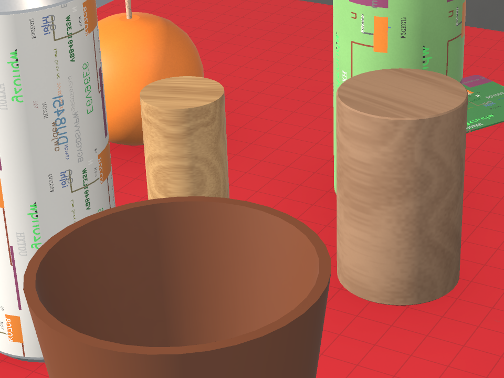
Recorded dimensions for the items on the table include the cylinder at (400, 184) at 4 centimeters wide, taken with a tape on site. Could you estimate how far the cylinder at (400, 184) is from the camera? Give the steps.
Real size ≈ 4.0 cm (from the question)
Edge pixels: (336, 186), (463, 186)
Size in pixels = 463 - 336 = 127 px
Focal length ≈ 1250 px
Distance from the camera = focal length · real size / size in pixels = 1250 · 4.0 / 127 = 39.4 cm
